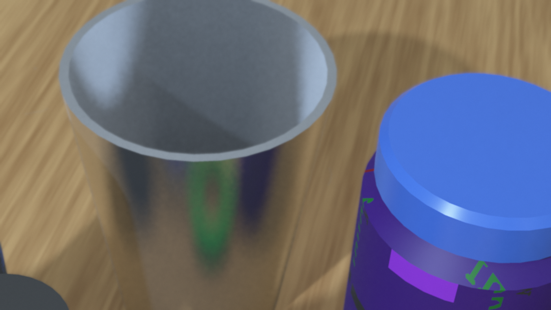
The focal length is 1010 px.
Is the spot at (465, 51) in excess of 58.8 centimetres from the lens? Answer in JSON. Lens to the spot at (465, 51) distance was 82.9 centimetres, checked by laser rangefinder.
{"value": true}
